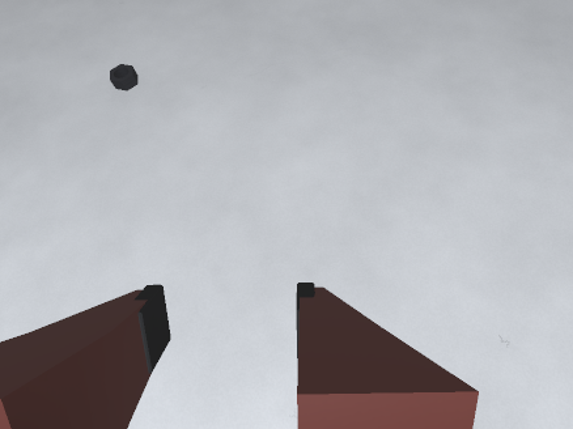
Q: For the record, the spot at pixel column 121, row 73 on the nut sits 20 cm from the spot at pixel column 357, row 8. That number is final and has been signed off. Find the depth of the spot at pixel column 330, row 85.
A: 26.2 cm
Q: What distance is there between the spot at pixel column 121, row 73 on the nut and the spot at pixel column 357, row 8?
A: 20 cm
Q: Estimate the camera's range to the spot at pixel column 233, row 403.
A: 17.1 cm
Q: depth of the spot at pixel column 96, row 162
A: 24.9 cm
